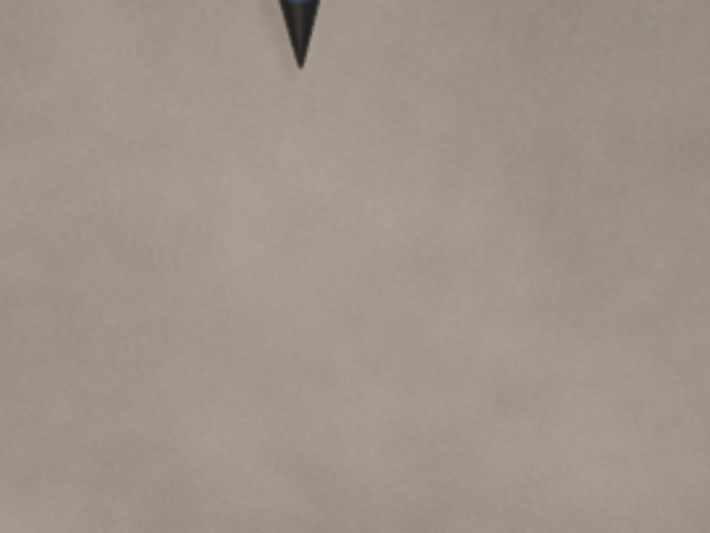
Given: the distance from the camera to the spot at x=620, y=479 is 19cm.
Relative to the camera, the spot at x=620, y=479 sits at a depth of 19cm.
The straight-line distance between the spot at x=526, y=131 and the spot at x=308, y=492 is 7cm.
